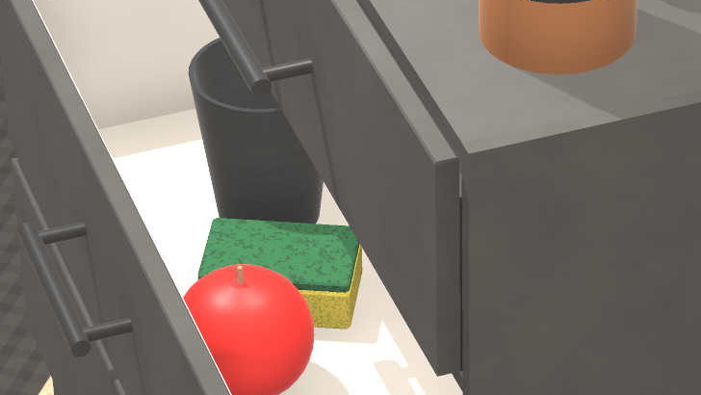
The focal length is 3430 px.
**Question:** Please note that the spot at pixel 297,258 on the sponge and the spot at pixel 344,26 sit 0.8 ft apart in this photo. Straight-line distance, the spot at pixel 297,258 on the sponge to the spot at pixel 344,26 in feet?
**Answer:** 0.8 ft

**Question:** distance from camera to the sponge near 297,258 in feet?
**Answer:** It's 5.9 ft away.

